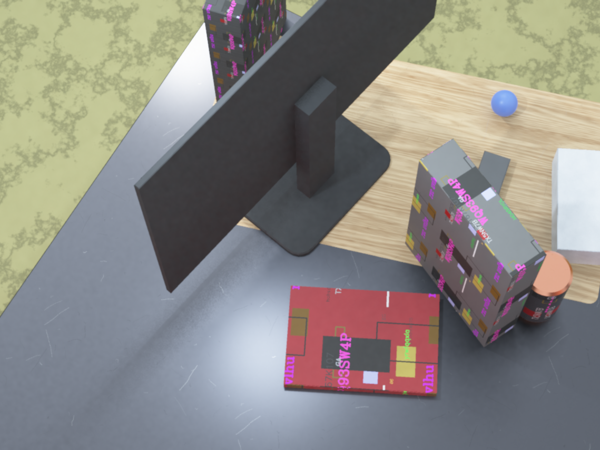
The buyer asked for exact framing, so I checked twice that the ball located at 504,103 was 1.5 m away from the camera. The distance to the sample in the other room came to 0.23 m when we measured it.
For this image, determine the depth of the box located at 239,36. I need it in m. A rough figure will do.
1.4
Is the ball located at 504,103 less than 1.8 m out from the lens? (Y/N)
Y
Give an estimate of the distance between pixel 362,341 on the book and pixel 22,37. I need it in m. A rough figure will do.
1
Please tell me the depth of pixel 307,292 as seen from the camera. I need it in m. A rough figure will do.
1.4
